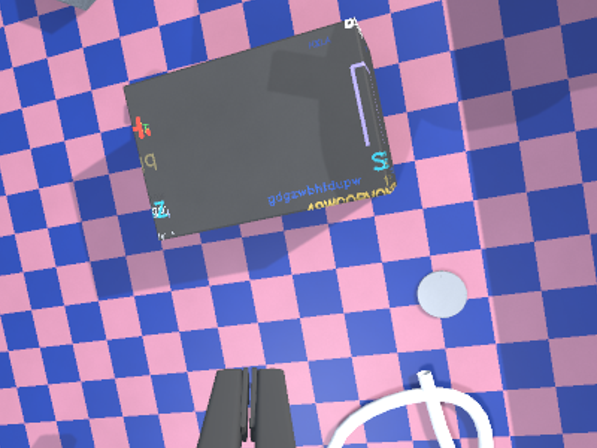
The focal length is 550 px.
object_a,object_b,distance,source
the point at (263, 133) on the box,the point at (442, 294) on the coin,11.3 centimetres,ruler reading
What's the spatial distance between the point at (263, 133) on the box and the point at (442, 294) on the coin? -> 11.3 centimetres.
